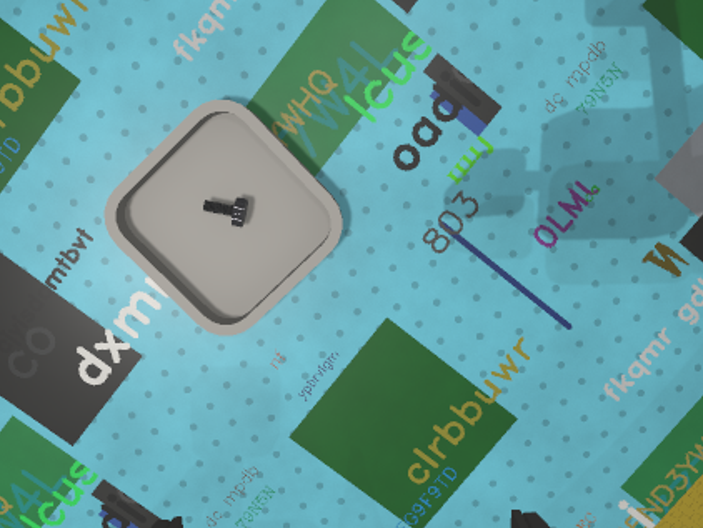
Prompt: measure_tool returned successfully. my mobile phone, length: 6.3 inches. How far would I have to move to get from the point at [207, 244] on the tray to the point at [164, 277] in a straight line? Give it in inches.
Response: approximately 1.5 inches

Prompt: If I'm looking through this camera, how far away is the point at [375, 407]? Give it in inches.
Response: approximately 18 inches

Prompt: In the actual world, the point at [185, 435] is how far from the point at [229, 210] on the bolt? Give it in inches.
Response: approximately 6.6 inches

